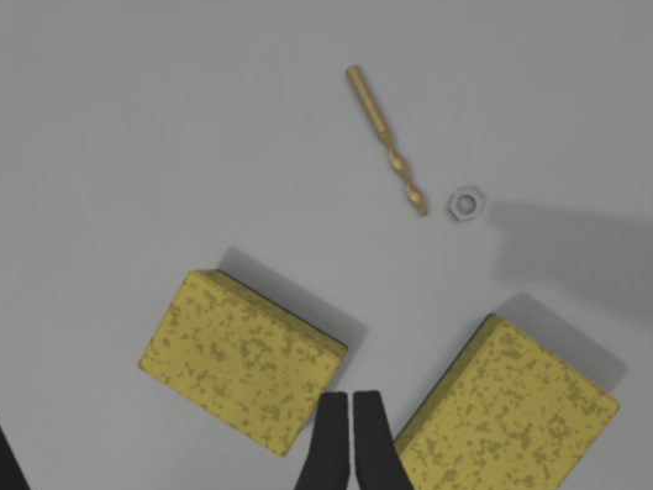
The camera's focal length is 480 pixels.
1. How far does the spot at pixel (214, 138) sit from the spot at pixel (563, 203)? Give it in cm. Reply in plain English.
Roughly 20.3 cm.
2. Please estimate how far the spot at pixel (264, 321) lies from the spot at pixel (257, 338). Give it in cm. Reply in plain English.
Approximately 1 cm.
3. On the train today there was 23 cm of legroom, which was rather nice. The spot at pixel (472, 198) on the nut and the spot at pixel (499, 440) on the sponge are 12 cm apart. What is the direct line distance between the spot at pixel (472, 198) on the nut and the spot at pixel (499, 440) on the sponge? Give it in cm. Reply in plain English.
12 cm
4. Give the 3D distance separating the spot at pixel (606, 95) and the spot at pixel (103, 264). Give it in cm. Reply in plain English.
It comes to 29.4 cm.
